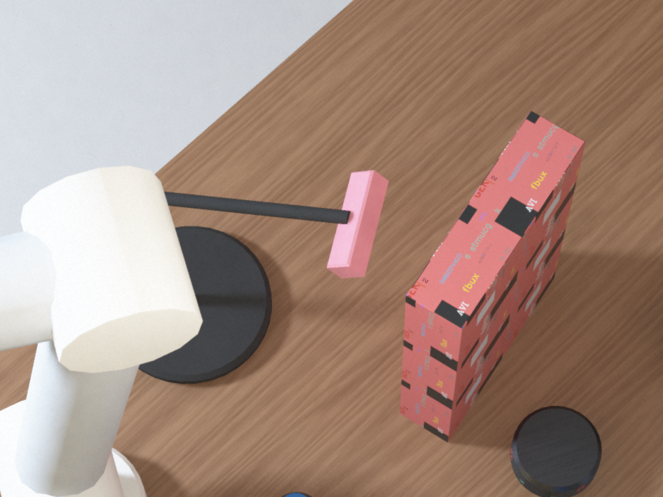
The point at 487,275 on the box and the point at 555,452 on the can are 1ft apart.
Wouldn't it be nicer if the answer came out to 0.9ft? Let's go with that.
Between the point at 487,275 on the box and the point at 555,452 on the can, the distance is 1ft.
